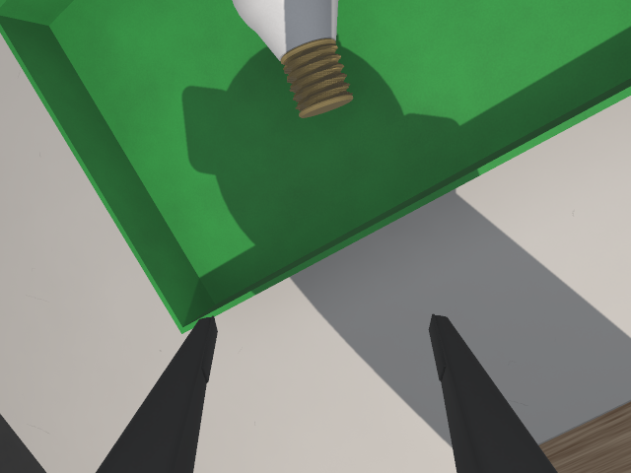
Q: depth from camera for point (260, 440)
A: approximately 299 millimetres
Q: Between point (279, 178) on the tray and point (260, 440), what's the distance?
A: approximately 163 millimetres
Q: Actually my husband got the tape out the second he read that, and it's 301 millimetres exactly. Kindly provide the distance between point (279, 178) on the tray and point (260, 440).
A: 301 millimetres
